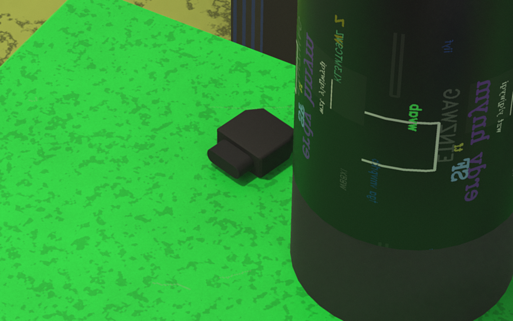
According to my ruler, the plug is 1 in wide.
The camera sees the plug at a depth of 30 in.
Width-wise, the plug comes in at 1 in.
